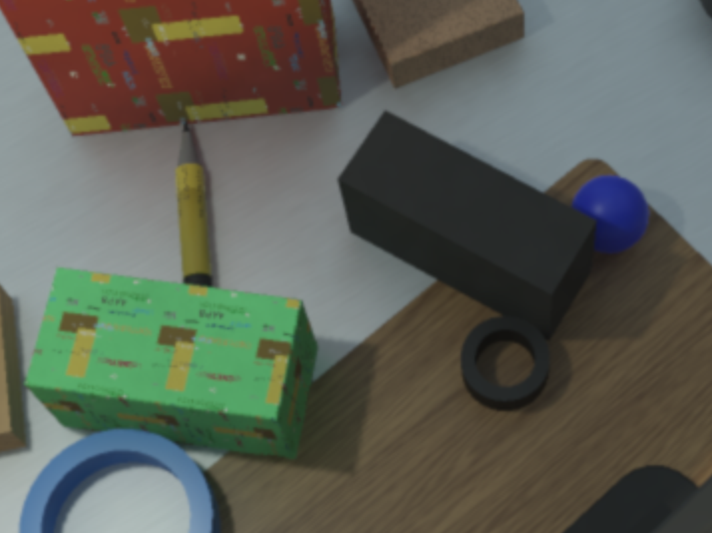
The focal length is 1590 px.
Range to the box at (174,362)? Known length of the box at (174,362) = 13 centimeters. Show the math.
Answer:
Real size = 13.0 cm (from the question)
Edges: (36, 342), (309, 381)
Size in the image = sqrt((309 - 36)^2 + (381 - 342)^2) = 276 px
Depth = focal length * real size / size in the image = 1590 * 13.0 / 276 = 74.9 cm
